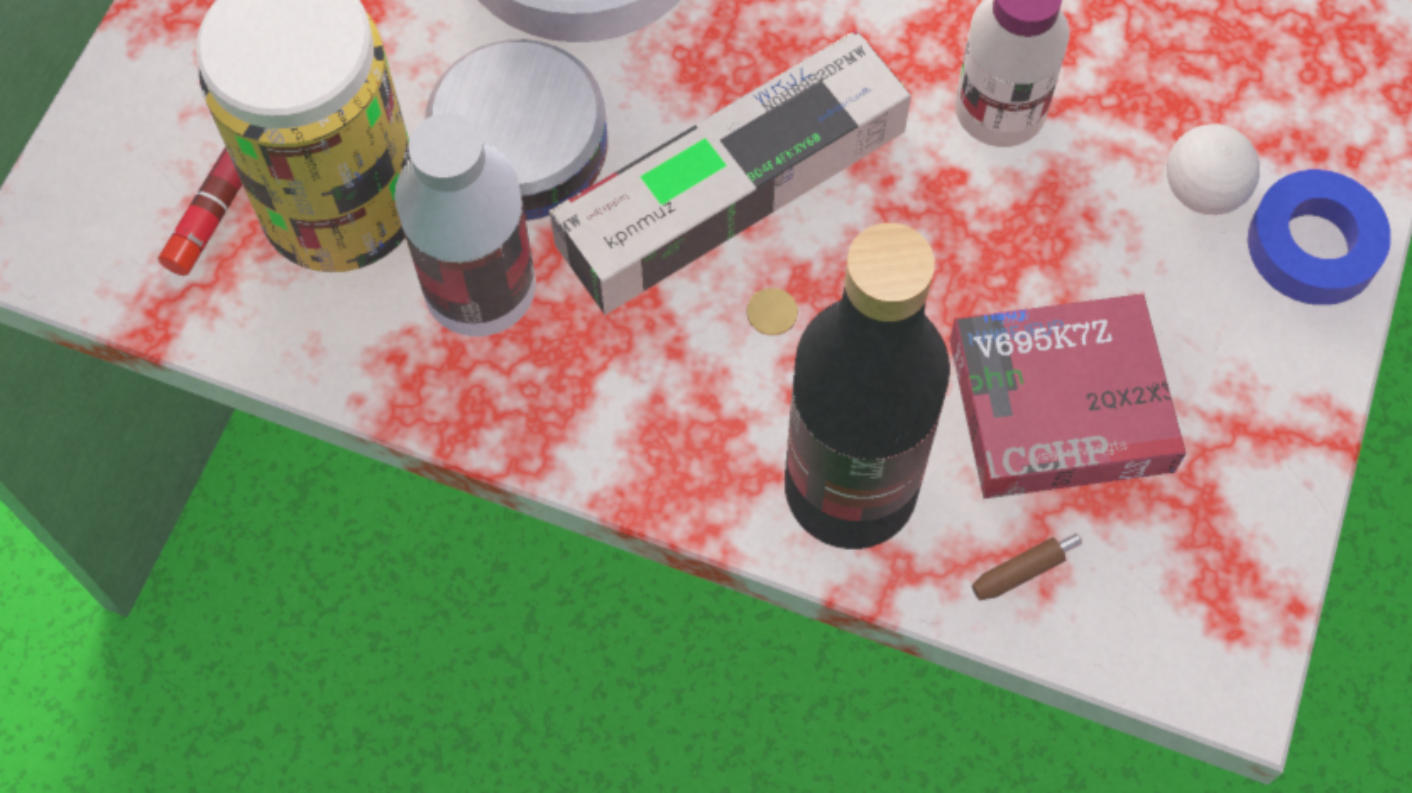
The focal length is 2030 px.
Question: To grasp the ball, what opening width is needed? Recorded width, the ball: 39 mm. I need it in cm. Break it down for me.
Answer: Physical span ≈ 3.9 cm (as stated)
There's nothing to calculate: the width is 3.9 cm.
